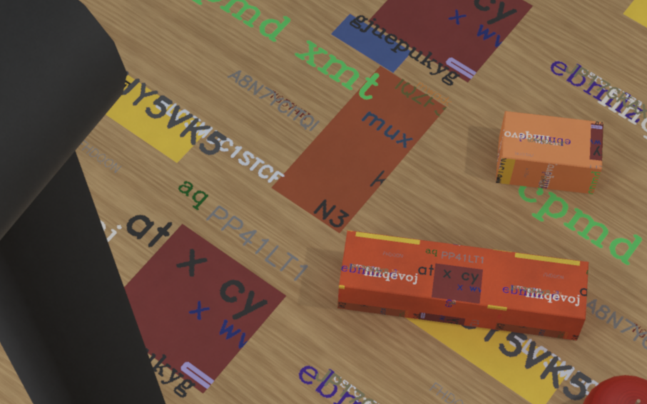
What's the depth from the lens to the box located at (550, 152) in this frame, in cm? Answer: Approximately 115cm.
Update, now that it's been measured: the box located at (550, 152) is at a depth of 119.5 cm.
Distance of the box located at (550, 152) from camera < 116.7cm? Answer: Nope.
